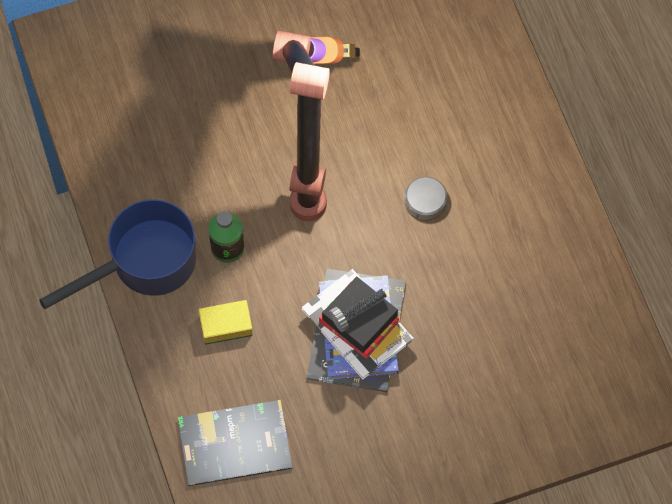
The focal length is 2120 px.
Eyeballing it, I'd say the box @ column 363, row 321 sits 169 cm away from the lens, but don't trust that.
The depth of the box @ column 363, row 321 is 407 cm.
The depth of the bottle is 414 cm.
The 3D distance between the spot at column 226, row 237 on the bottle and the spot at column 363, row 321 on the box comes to 32 cm.
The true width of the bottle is 7 cm.
